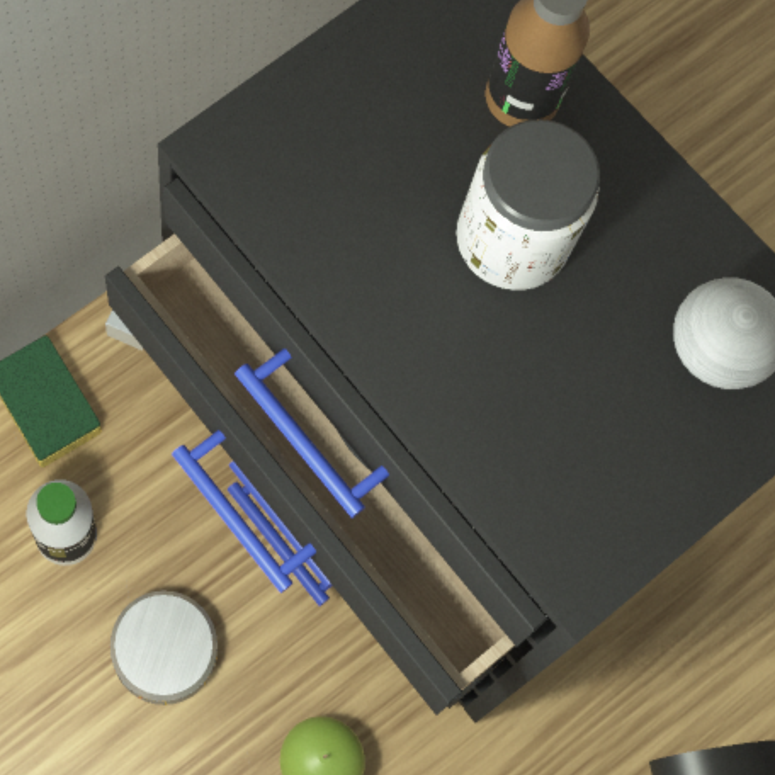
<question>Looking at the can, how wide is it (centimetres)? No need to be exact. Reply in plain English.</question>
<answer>Edge to edge, the can spans 8 cm.</answer>
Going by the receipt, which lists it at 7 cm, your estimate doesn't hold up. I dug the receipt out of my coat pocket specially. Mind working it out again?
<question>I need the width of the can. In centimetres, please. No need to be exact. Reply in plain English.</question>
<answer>The true width of the can is 7 cm.</answer>
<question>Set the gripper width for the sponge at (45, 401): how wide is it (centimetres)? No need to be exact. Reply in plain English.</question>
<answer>The true width of the sponge at (45, 401) is 5 cm.</answer>
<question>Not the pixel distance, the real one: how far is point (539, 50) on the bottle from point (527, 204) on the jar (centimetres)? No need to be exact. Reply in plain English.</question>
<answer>The Euclidean distance from point (539, 50) on the bottle to point (527, 204) on the jar measures 9 cm.</answer>
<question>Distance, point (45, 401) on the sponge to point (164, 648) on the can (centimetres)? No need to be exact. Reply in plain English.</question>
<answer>The straight-line distance between point (45, 401) on the sponge and point (164, 648) on the can is 19 cm.</answer>
